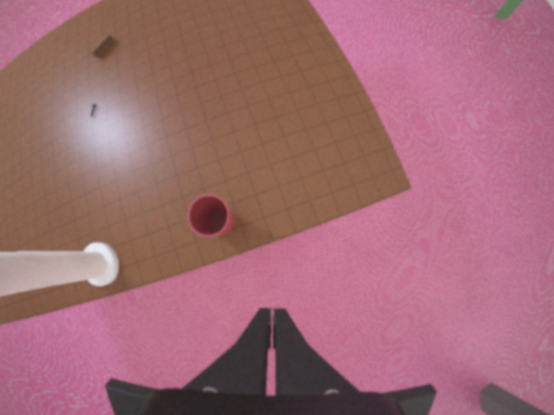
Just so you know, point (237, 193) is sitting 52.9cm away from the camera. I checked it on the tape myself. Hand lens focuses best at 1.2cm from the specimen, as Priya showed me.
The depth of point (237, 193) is 52.9cm.
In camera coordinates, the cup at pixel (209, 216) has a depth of 50.9cm.
